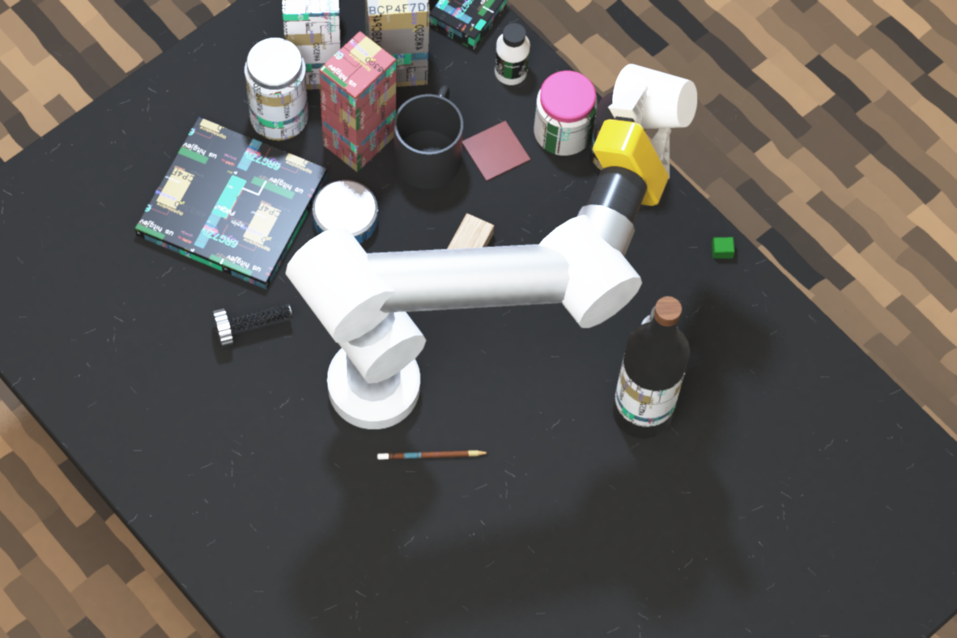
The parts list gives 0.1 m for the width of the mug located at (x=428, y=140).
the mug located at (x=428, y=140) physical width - 0.1 m
